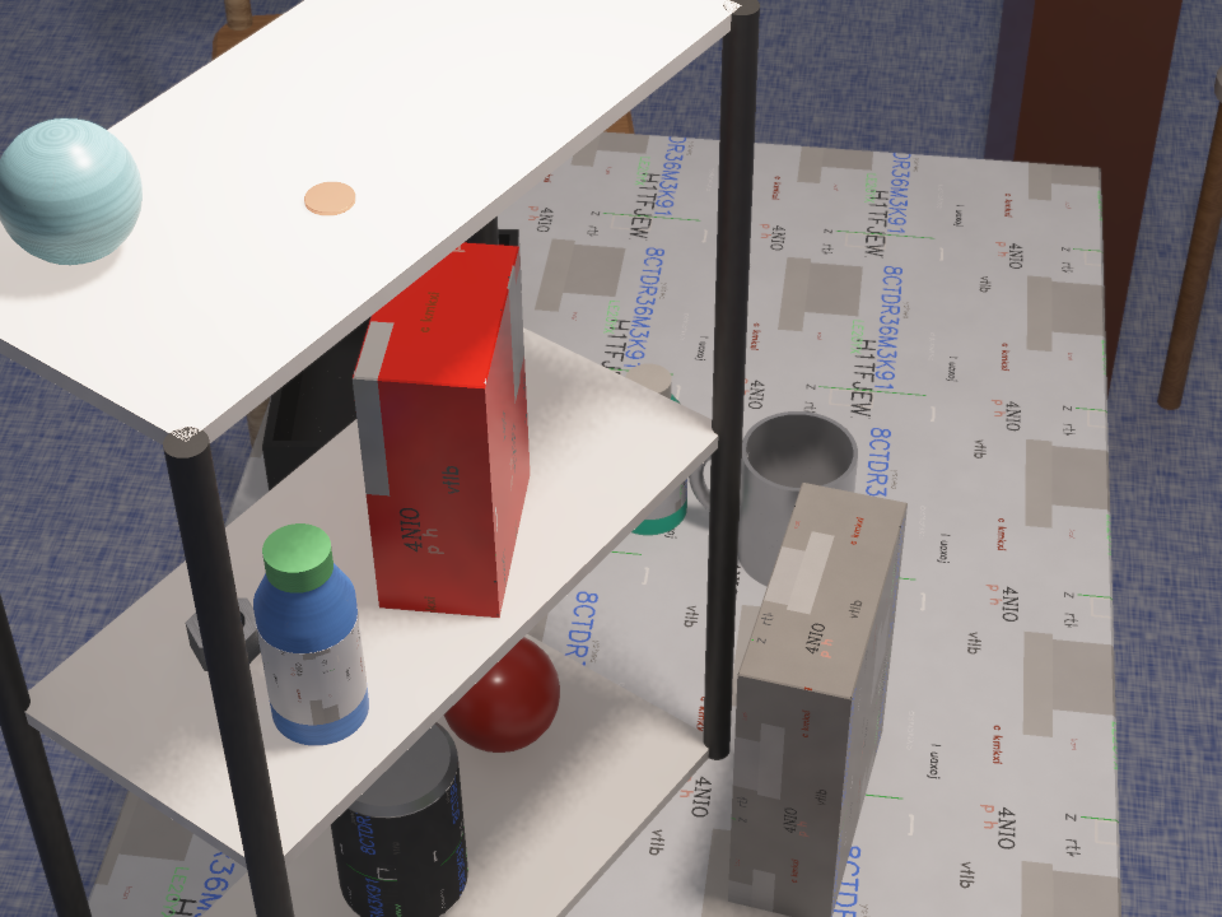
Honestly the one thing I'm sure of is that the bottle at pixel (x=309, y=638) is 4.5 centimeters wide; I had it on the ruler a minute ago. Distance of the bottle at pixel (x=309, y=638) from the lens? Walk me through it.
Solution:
Physical span ≈ 4.5 cm (given)
Edges: (260, 642), (359, 626)
Span in pixels = √((359 − 260)² + (642 − 626)²) = 100 px
Focal length ≈ 2290 px
Depth = focal length × physical span / span in pixels = 2290 × 4.5 / 100 = 103.0 cm
